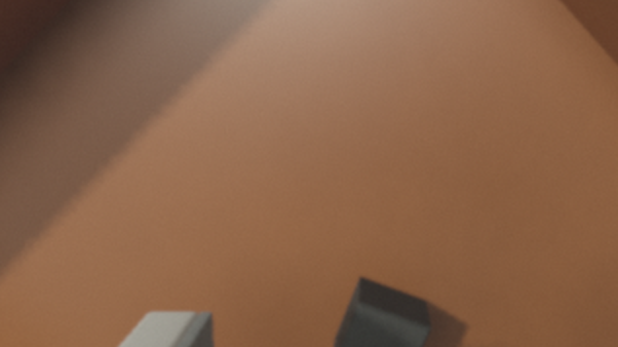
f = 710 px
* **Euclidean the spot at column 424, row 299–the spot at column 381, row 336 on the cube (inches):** 1
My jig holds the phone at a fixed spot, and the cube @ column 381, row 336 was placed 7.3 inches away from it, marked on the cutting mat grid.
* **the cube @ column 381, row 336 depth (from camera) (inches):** 7.3
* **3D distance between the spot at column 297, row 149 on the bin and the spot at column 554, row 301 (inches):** 3.4
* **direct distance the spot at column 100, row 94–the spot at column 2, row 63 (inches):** 1
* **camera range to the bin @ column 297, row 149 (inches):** 7.8
